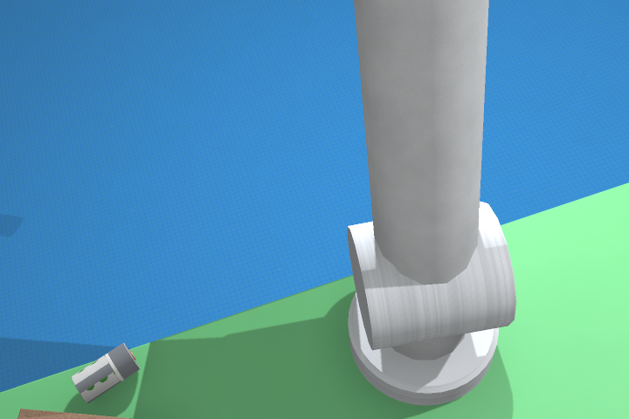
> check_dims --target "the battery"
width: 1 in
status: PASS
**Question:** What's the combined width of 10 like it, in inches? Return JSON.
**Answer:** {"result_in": 10}

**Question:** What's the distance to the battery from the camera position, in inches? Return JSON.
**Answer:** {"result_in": 24.1}

